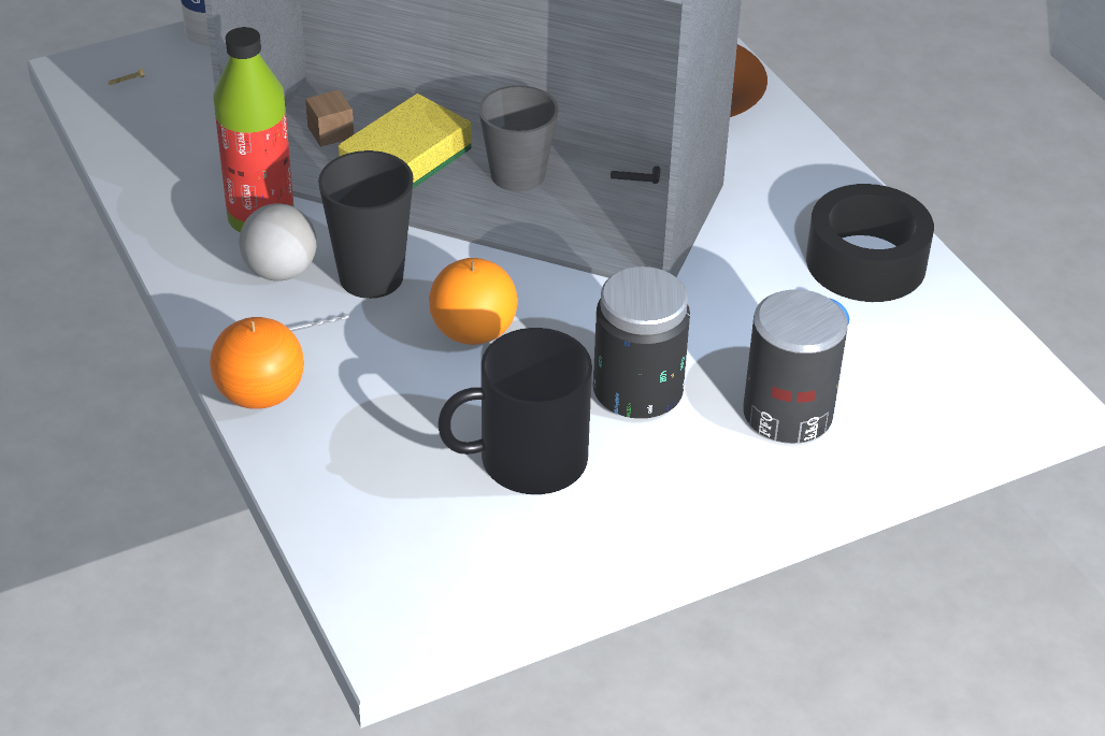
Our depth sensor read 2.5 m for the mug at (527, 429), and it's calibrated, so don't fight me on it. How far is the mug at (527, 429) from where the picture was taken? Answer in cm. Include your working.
Distance from the camera ≈ 250.0 cm (as stated)
So the depth is 250.0 cm.
